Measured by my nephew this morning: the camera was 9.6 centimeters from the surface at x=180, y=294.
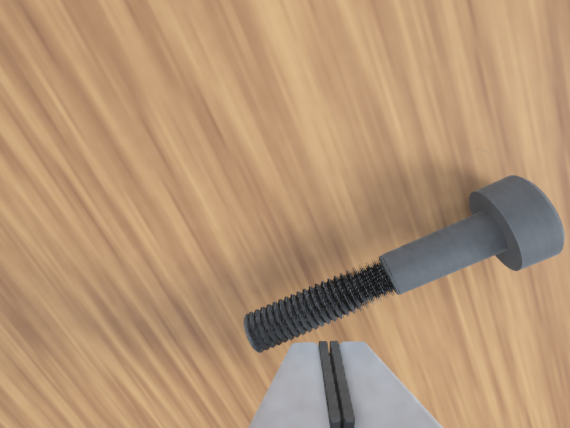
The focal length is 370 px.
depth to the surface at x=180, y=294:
9.6 centimeters
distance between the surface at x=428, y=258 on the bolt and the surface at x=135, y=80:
7.3 centimeters
